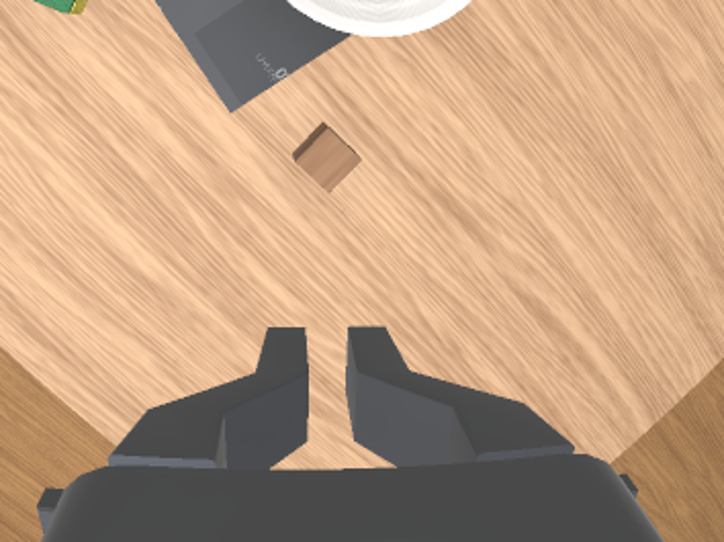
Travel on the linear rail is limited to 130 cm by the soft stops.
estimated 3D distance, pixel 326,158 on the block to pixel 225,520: 33.3 cm
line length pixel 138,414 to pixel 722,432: 174.5 cm
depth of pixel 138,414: 47.2 cm
